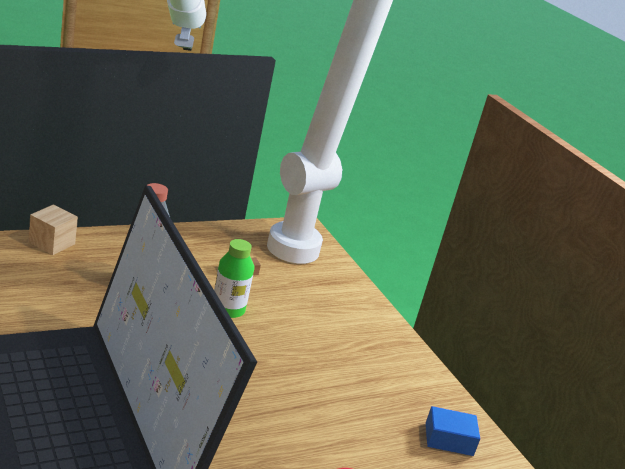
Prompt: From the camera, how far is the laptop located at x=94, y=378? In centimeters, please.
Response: 107.4 cm.

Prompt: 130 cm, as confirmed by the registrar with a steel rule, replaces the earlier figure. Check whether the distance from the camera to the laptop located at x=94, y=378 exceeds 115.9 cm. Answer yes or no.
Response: Yes.

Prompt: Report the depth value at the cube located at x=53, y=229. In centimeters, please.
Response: 156.1 cm.

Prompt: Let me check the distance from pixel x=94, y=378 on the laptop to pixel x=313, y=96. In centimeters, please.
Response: 383.2 cm.

